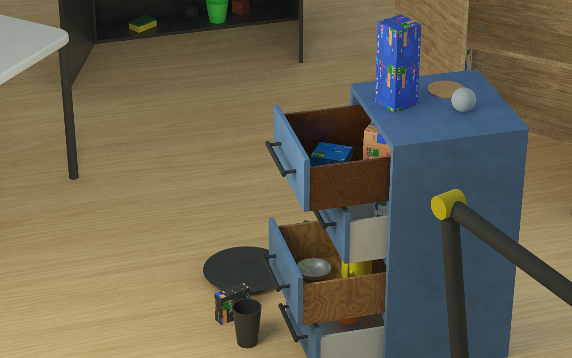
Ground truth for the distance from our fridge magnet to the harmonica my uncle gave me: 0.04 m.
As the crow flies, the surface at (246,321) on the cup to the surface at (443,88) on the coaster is 0.73 m.
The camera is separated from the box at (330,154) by 3.4 m.
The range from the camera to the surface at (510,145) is 3.26 m.
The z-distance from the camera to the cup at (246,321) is 3.54 m.
